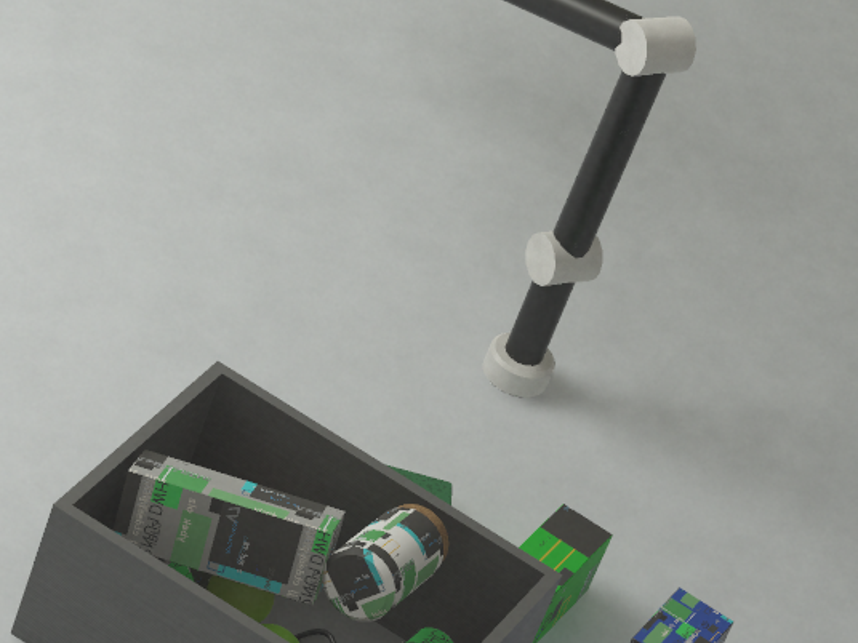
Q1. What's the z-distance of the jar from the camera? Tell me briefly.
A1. 3.9 m or so.

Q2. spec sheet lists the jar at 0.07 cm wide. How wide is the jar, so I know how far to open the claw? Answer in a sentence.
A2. 0.07 cm can't be right. It looks like about 0.07 m.

